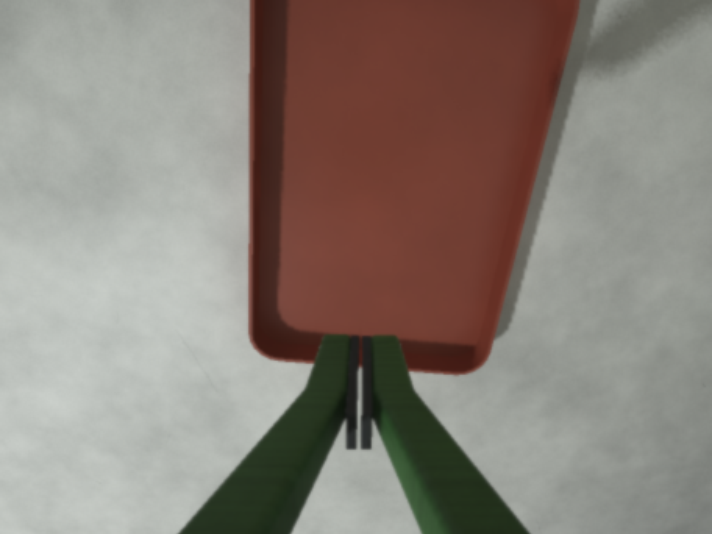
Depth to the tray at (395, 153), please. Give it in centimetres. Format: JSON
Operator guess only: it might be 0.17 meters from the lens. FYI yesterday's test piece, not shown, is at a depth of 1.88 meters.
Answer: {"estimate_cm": 22.2}
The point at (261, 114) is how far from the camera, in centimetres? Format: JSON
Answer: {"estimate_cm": 21.5}
